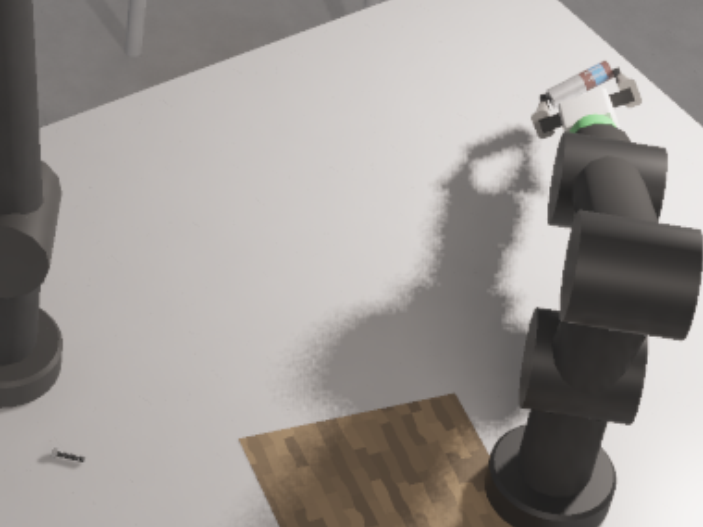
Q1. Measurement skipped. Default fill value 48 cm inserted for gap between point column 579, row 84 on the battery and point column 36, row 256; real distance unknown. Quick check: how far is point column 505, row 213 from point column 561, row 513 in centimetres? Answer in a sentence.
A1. Measured point to point, point column 505, row 213 and point column 561, row 513 are 43 cm apart.

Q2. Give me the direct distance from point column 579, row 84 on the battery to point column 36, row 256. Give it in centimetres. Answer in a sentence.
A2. Measured point to point, point column 579, row 84 on the battery and point column 36, row 256 are 67 cm apart.

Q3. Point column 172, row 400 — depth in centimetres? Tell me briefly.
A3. Point column 172, row 400 is at a depth of 232 cm.

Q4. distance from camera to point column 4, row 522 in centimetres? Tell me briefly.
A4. Point column 4, row 522 sits 219 cm from the camera.

